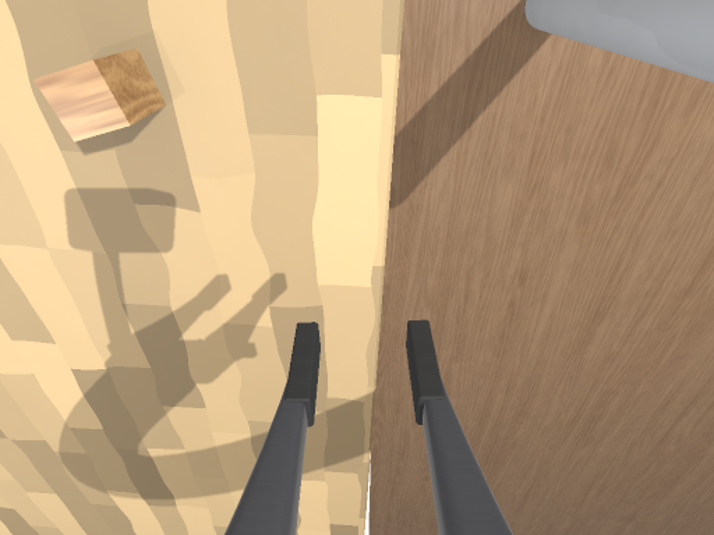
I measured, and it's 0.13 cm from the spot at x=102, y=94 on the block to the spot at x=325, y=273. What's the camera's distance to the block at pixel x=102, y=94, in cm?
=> About 18.4 cm.
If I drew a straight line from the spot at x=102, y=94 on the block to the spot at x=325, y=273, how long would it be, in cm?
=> Roughly 16.1 cm. The 0.13 cm figure must have the wrong number or unit.
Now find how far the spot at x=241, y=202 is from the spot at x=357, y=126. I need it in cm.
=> It comes to 8.8 cm.
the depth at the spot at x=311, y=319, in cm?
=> Looks like 31.1 cm.
